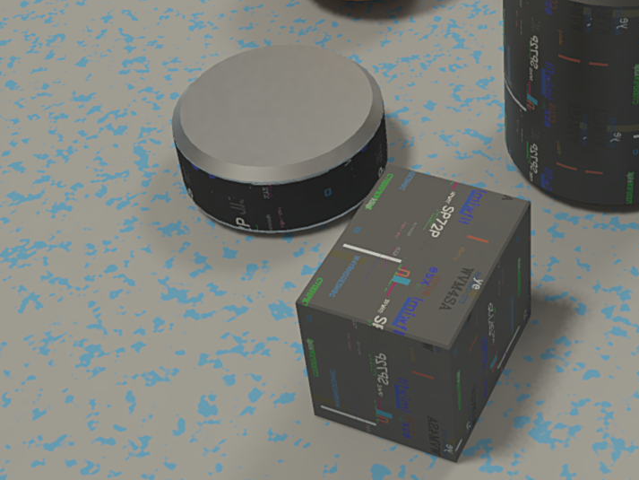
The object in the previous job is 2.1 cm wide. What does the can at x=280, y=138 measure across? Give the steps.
Distance from the camera ≈ 52.8 cm
Edge pixels: (178, 155), (385, 121)
Apparent span = √((385 − 178)² + (155 − 121)²) = 210 px
Focal length ≈ 1350 px
True span = distance from the camera × apparent span ÷ focal length = 52.8 × 210 ÷ 1350 = 8.2 cm
